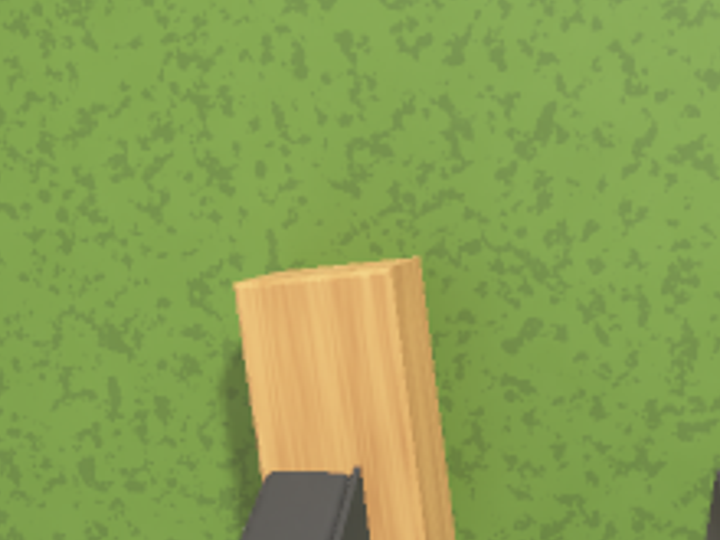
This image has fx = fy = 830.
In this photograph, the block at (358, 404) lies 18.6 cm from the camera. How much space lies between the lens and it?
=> 18.6 cm
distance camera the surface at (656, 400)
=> 18.8 cm
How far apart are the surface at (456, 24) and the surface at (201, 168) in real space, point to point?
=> 7.4 cm
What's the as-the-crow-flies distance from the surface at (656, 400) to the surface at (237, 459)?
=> 10.8 cm
